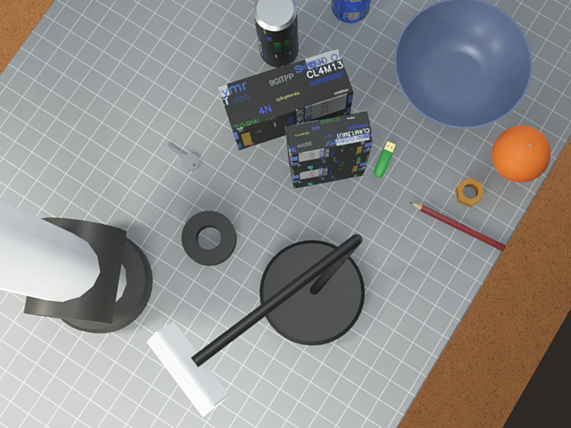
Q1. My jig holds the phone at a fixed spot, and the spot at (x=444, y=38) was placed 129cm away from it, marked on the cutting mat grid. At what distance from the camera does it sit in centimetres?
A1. 129cm

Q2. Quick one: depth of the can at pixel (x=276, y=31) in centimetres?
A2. 115.6cm

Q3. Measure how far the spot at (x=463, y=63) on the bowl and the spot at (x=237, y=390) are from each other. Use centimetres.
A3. 60.8cm

